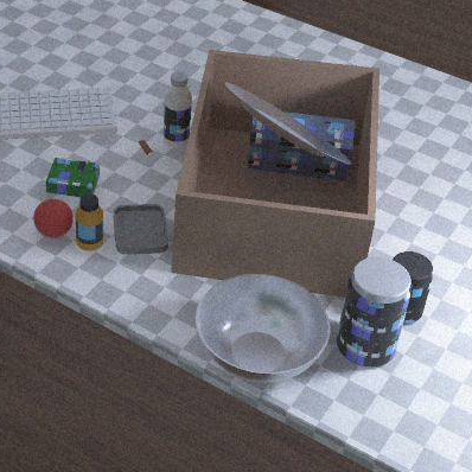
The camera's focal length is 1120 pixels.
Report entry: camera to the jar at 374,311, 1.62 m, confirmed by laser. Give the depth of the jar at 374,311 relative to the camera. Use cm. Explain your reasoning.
Depth ≈ 162.0 cm (from the question)
No estimate is needed, so the answer is 162.0 cm.
